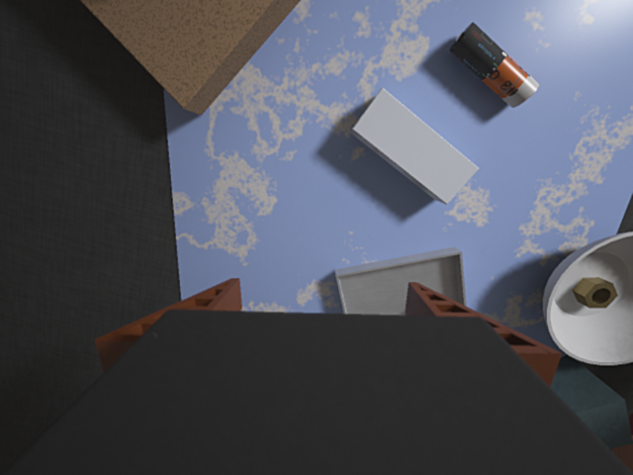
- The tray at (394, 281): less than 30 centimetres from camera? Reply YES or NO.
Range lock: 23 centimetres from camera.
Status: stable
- YES.
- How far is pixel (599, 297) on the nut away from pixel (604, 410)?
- 8.5 centimetres.
